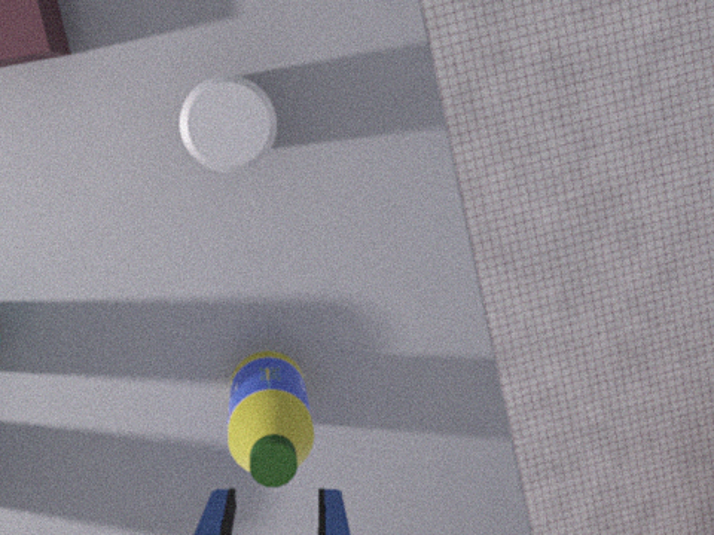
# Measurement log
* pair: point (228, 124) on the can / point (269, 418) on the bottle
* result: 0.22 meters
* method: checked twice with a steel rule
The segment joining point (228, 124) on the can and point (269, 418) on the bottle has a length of 0.22 meters.
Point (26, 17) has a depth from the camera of 0.521 meters.
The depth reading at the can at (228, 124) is 0.474 meters.
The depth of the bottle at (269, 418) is 0.56 meters.
